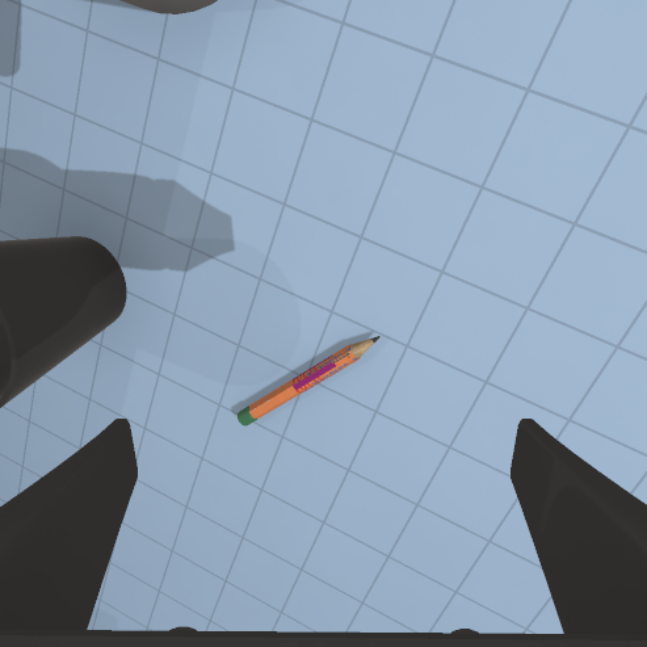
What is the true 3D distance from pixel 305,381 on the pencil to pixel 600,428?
15.2 cm

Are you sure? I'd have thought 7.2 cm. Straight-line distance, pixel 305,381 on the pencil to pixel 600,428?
15.2 cm

